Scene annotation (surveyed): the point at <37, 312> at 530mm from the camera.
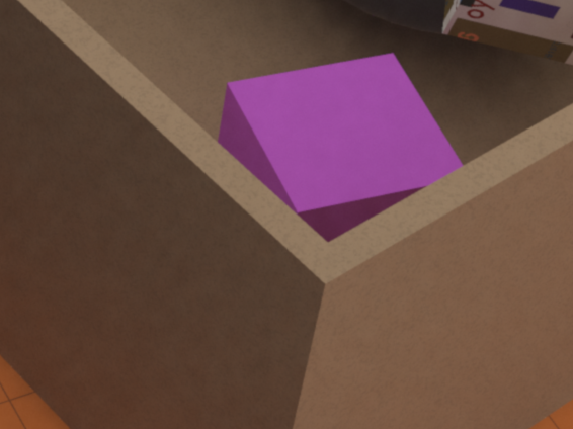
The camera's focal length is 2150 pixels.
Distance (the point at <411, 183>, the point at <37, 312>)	100mm
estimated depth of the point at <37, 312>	530mm
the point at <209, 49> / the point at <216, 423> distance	188mm
